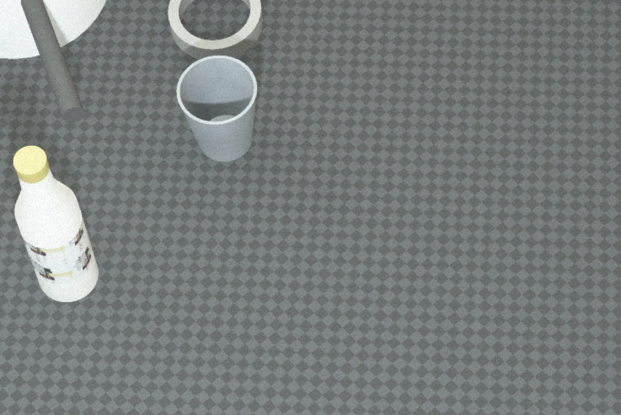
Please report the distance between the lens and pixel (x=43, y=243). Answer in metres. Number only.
2.12
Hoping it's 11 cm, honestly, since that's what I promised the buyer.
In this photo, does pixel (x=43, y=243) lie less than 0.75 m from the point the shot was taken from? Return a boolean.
false
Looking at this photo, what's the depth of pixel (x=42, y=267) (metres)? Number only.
2.17
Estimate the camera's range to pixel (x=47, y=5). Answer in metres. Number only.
2.3
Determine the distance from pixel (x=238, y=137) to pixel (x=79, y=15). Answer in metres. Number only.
0.24
